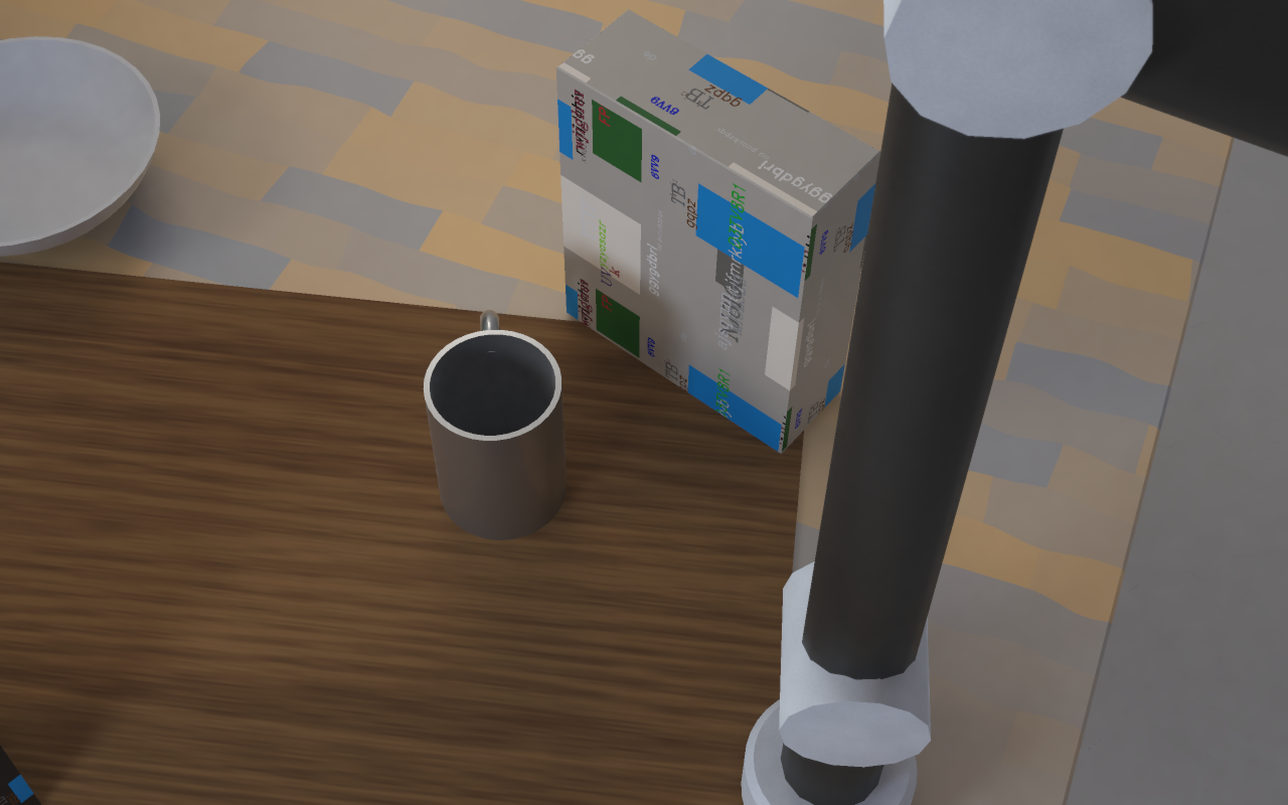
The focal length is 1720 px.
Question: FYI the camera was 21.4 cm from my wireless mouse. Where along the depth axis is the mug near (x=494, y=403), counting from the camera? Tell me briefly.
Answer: Around 91.6 cm.

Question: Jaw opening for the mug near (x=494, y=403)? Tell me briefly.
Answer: Close to 6.6 cm.

